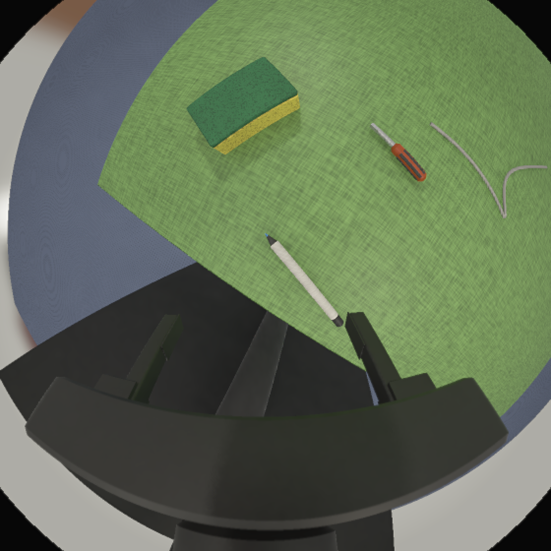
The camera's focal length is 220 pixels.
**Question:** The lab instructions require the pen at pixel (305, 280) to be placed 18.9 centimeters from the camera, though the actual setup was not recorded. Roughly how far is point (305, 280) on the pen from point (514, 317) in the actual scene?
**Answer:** About 34.7 centimeters.

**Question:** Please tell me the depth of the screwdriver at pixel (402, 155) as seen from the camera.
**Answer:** About 16 centimeters.

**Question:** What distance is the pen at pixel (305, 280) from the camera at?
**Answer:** About 21.5 centimeters.

